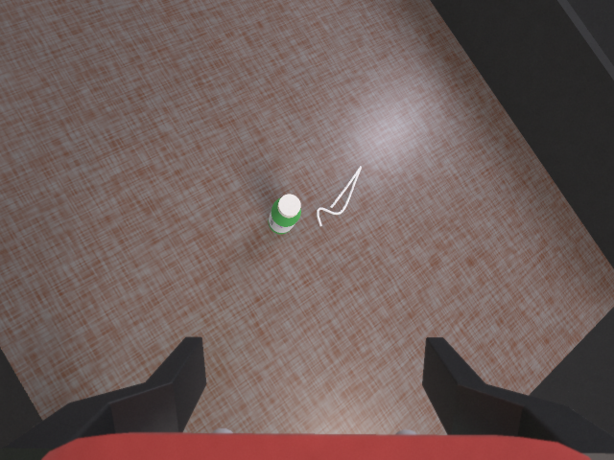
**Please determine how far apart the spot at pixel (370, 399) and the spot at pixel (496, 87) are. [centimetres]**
68.5 centimetres

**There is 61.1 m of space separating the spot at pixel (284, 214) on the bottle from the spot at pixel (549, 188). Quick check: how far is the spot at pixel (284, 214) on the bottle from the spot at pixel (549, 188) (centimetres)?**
It looks closer to 61.1 centimetres, so I'd double-check that 61.1 m.

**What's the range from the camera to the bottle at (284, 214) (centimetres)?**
38.4 centimetres

